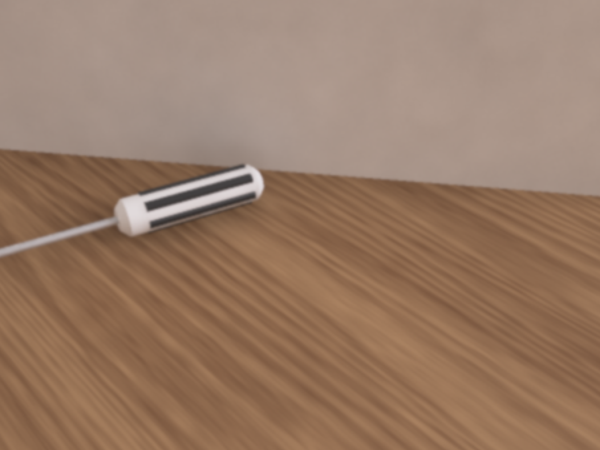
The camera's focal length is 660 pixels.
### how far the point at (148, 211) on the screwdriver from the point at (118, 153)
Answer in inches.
2.4

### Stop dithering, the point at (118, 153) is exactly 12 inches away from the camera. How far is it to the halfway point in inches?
6

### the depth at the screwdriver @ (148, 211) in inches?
10

